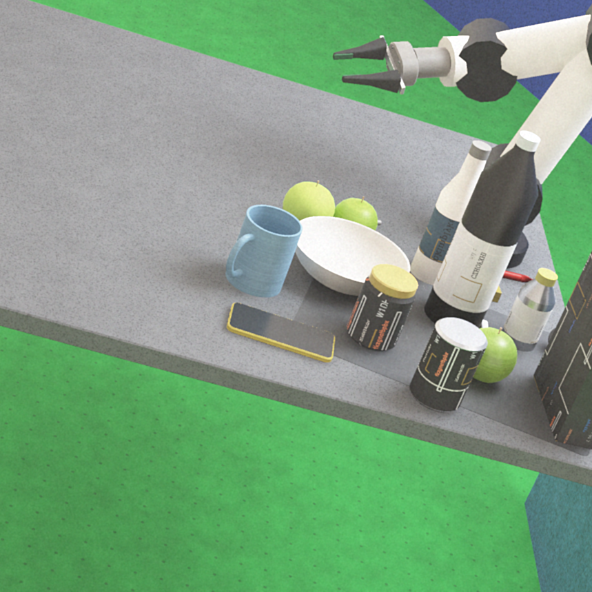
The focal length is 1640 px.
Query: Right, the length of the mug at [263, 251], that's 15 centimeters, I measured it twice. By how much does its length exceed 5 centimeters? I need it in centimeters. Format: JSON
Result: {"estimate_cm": 10}
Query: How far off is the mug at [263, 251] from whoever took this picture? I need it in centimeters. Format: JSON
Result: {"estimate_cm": 260}
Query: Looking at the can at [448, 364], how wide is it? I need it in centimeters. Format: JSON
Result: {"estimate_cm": 8}
